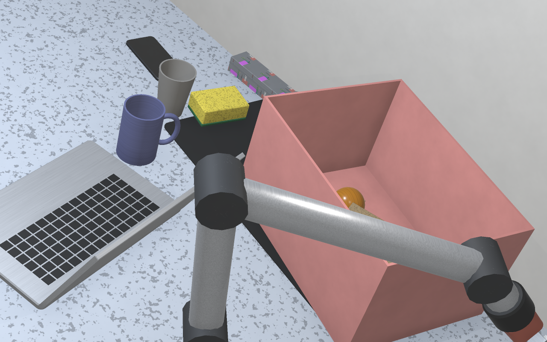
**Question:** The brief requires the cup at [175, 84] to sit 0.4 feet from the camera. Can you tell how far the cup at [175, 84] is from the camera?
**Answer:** 5.6 feet

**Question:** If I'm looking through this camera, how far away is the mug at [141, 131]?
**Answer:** 5.2 feet

